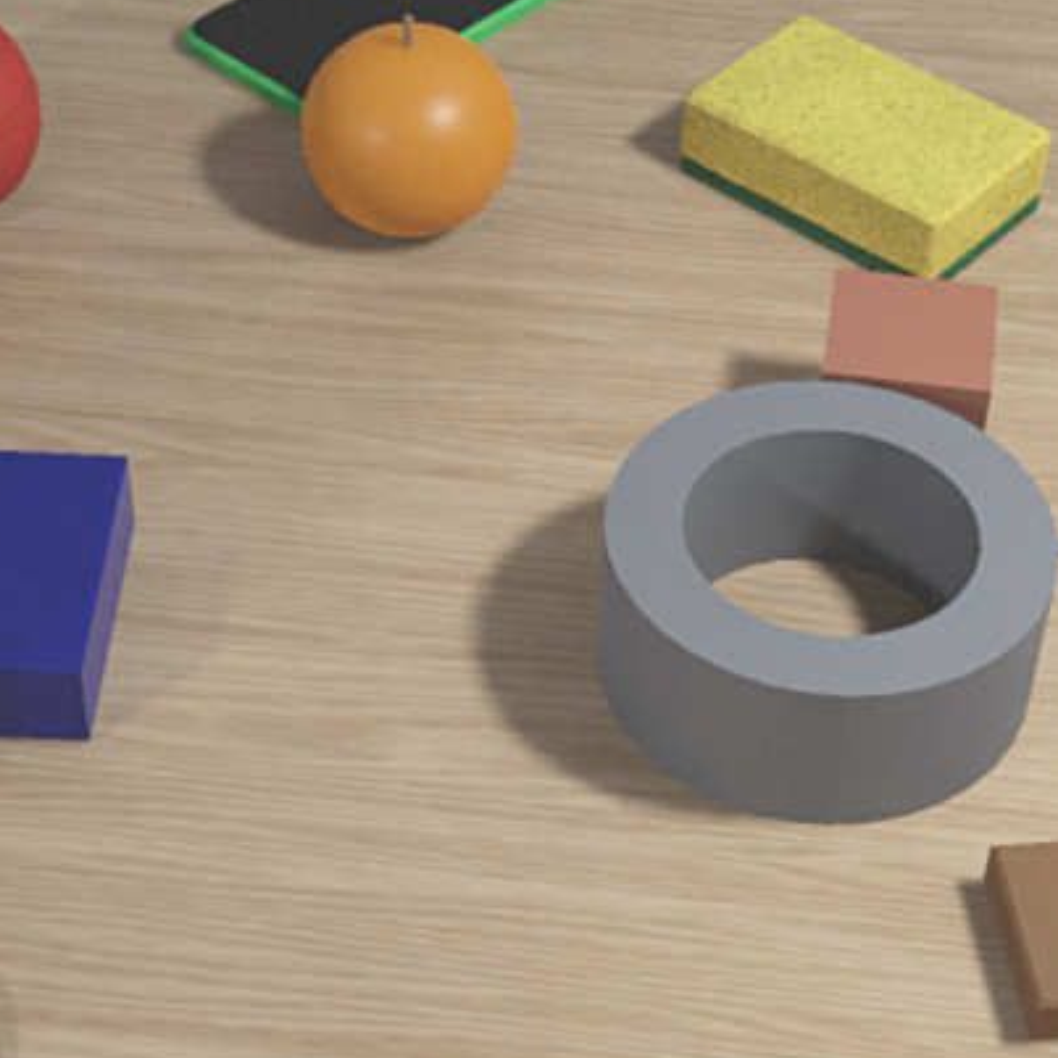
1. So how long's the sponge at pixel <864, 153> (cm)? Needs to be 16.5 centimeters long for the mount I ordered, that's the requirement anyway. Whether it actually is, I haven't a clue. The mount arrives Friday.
About 10.6 centimeters
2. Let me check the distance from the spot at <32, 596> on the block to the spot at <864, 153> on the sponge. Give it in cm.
About 30.1 centimeters
